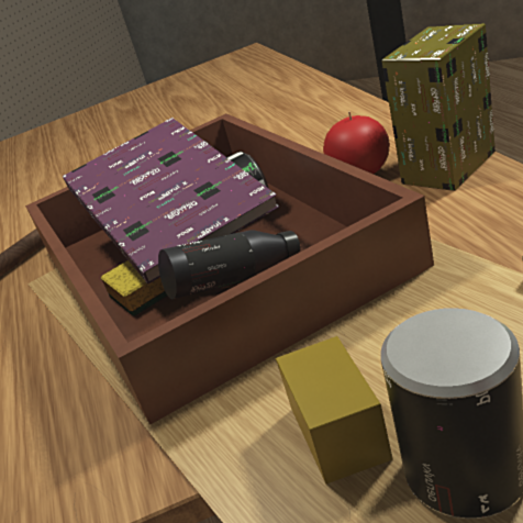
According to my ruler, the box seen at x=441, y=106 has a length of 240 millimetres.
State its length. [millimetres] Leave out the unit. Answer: 240
